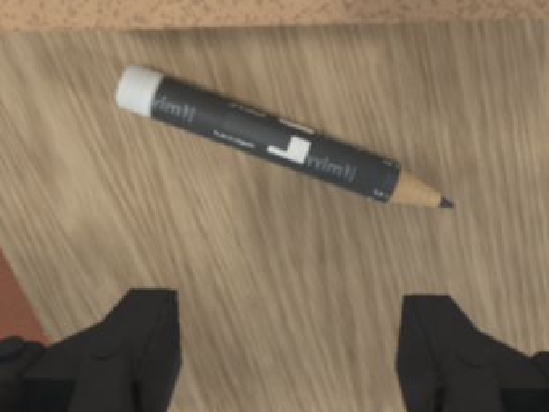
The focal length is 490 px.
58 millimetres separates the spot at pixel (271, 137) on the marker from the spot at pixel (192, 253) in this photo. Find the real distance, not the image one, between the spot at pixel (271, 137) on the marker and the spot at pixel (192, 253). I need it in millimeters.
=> 58 millimetres
